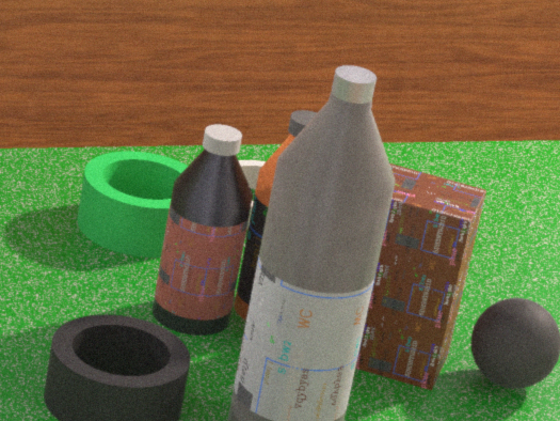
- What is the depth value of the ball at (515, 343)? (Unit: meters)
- About 2 meters
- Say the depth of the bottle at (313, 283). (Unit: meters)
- About 1.81 meters
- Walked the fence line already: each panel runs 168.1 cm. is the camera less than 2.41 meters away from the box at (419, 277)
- Yes
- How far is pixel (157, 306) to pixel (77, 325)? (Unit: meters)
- About 0.14 meters
